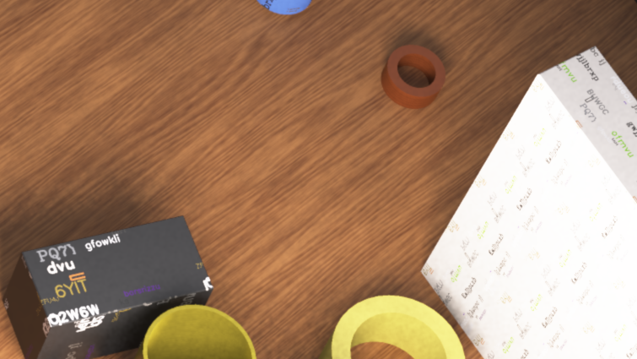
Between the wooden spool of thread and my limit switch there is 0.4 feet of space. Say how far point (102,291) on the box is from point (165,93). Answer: Measured point to point, point (102,291) on the box and point (165,93) are 0.8 feet apart.
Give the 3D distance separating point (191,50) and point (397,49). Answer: Between point (191,50) and point (397,49), the distance is 0.5 feet.
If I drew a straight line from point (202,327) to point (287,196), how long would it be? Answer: The direct distance between point (202,327) and point (287,196) works out to 0.6 feet.
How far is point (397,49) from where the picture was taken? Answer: The camera sees point (397,49) at a depth of 10 feet.
